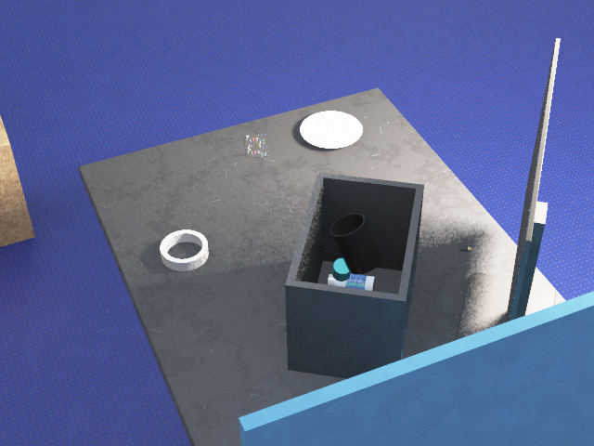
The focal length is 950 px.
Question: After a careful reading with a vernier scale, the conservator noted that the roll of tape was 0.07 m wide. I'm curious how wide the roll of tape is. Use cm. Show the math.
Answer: Real span = 7.0 cm (as stated)
So the width is 7.0 cm.
